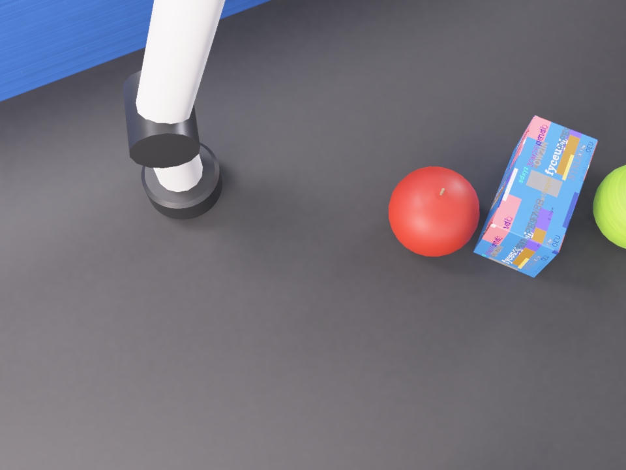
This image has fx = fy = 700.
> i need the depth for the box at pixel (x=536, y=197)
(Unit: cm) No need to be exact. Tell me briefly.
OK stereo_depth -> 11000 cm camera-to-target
It looks closer to 63 cm, so I'd double-check that 11000 cm.
